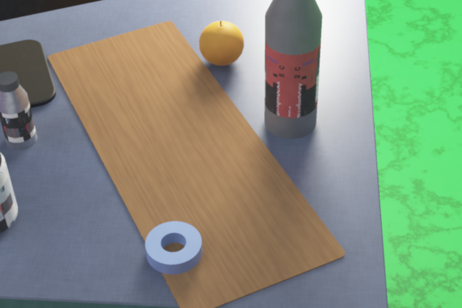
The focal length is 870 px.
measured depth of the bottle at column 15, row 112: 120.8 centimeters.
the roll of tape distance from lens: 106.7 centimeters.
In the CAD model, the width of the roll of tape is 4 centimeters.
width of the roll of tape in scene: 4 centimeters.
